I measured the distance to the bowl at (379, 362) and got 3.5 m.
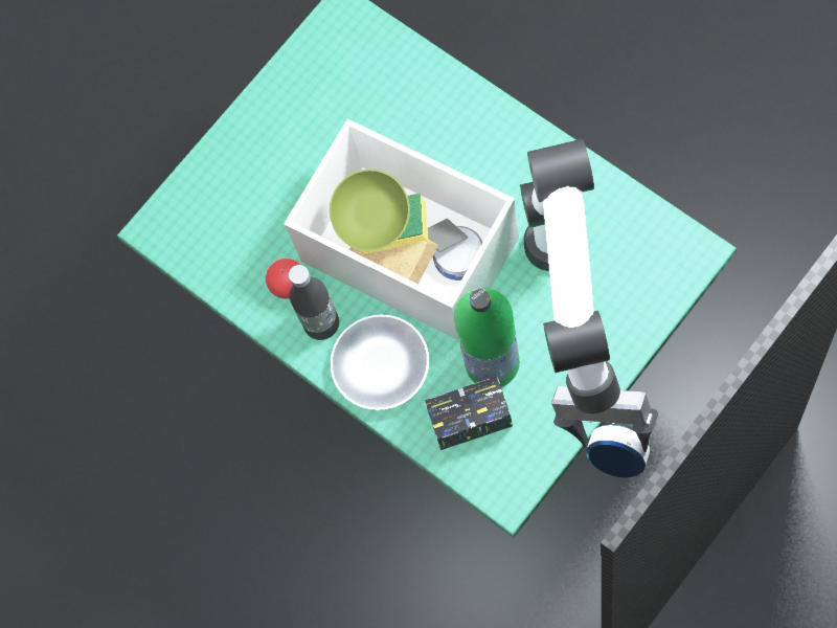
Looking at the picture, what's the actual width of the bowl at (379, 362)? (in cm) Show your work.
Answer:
Depth ~ 350.0 cm (your figure)
Endpoints: (331, 362), (428, 362)
Span in pixels = 428 - 331 = 97 px
Focal length ~ 1800 px
Real span = depth * span in pixels / focal length = 350.0 * 97 / 1800 = 18.9 cm
